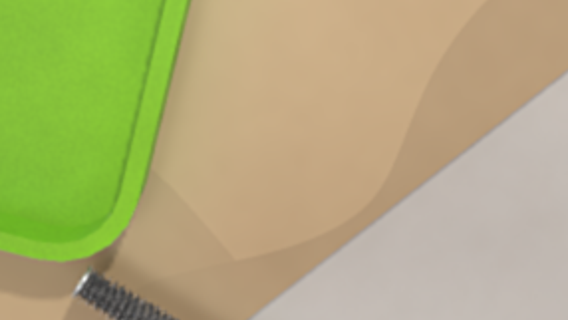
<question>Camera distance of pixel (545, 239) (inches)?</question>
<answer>I'd say 7 inches.</answer>
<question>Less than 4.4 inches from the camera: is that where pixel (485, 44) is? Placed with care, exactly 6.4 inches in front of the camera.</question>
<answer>Nope</answer>
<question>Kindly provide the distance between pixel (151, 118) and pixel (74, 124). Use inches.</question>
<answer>It comes to 0.8 inches.</answer>
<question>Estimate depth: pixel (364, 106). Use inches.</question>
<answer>6.5 inches from the camera.</answer>
